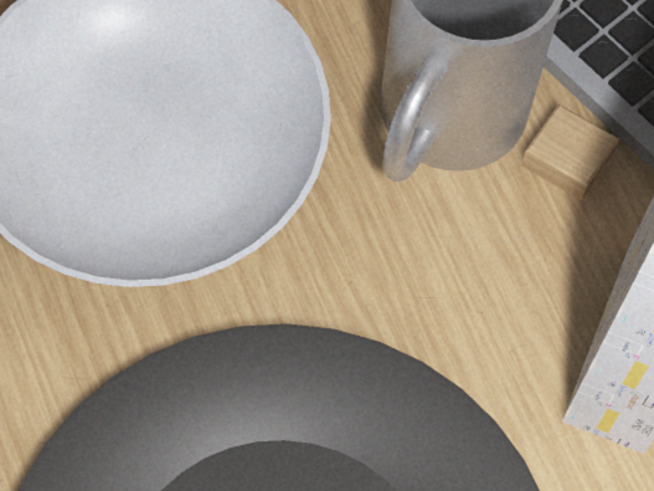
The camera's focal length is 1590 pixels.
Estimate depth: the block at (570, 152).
71.5 centimetres

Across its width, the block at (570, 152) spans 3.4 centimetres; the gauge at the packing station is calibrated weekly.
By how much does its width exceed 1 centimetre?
2.4 centimetres

